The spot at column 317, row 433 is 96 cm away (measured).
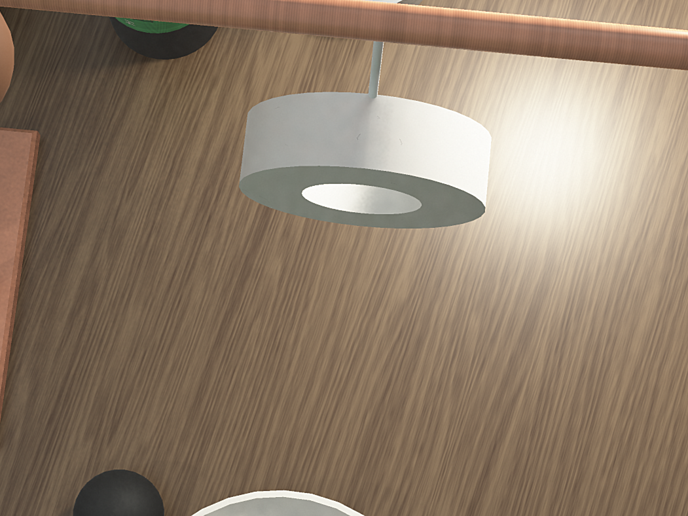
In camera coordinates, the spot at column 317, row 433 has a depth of 96 cm.
